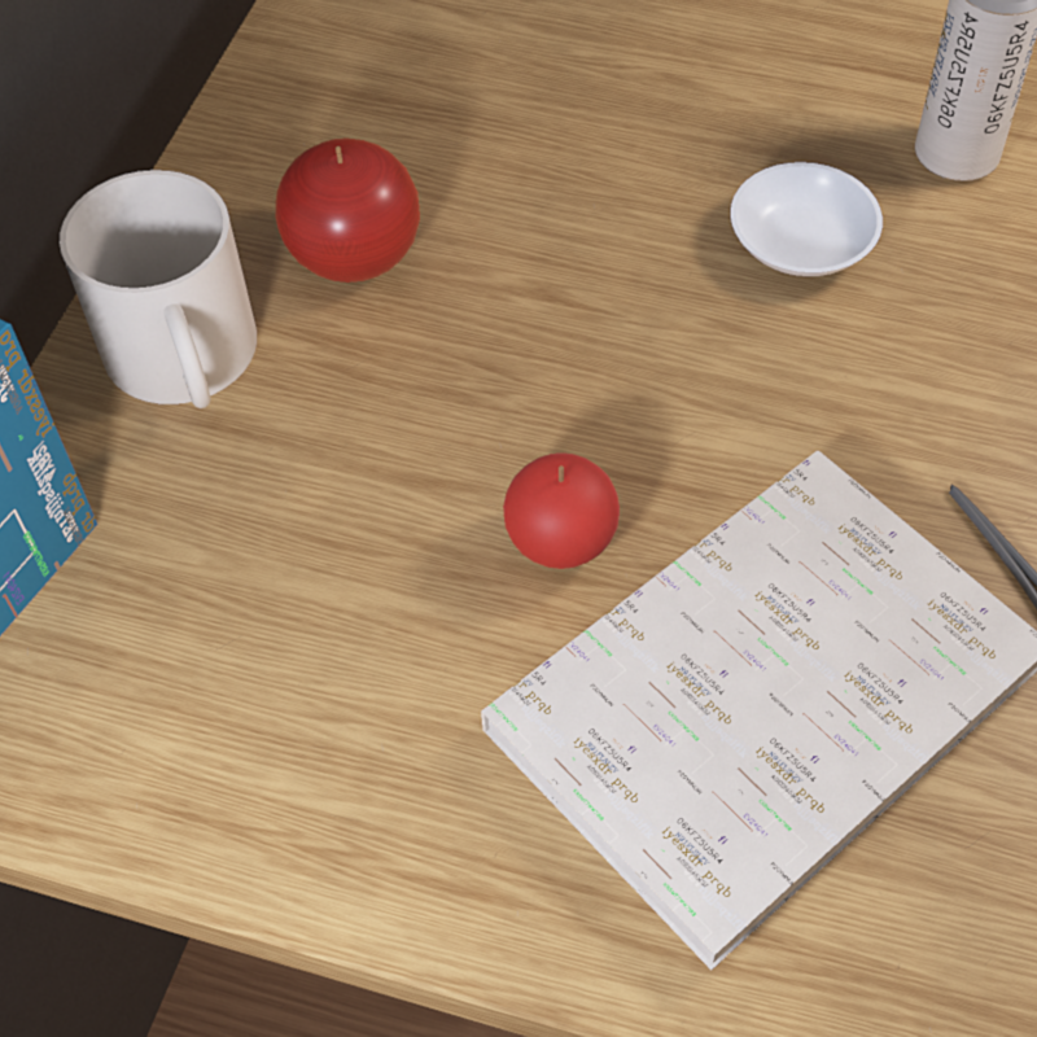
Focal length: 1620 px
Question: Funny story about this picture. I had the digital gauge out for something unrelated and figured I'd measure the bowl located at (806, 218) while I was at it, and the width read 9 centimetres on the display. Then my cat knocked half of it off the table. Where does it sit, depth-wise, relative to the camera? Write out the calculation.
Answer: Physical span: about 9.0 cm (as stated)
Endpoints: (731, 219), (882, 219)
Span in pixels = 882 - 731 = 151 px
Depth = focal length * physical span / span in pixels = 1620 * 9.0 / 151 = 96.6 cm
